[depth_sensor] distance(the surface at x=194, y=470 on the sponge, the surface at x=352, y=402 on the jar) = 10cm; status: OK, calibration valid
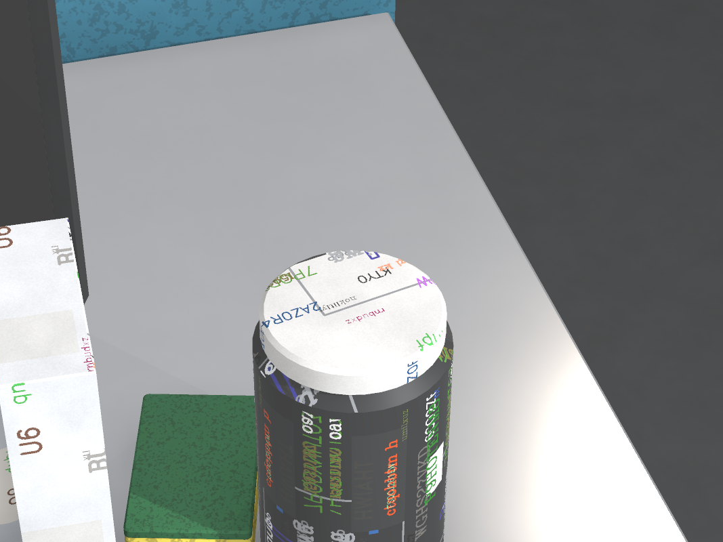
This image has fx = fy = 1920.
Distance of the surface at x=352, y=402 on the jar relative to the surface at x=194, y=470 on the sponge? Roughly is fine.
10cm
